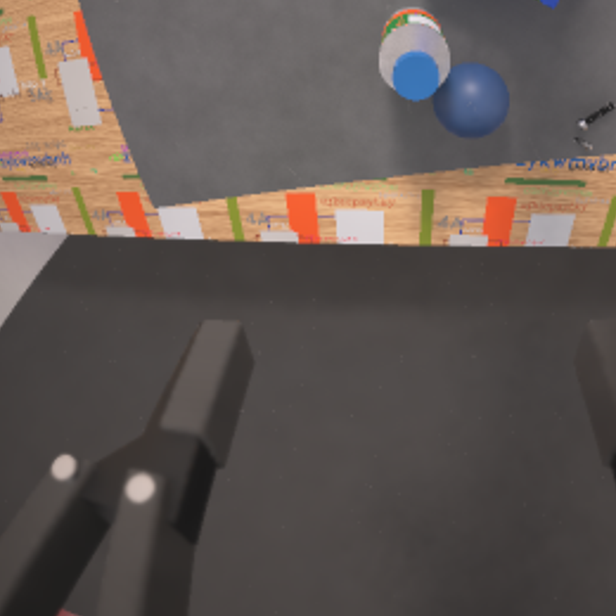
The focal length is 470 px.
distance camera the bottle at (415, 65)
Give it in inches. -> Approximately 10 inches.
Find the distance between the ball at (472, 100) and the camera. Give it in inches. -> Approximately 12.7 inches.
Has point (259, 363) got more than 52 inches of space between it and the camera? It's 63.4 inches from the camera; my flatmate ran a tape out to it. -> Yes.
